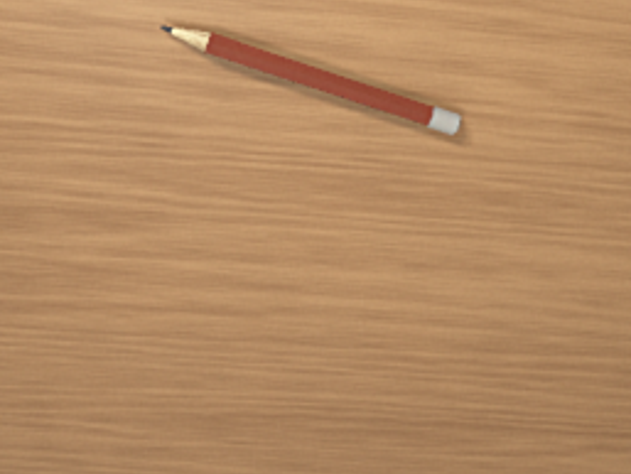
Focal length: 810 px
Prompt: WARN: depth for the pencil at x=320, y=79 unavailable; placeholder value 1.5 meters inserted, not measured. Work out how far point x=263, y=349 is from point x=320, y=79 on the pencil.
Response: 0.181 meters.

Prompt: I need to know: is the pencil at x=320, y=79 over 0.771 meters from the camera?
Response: No.

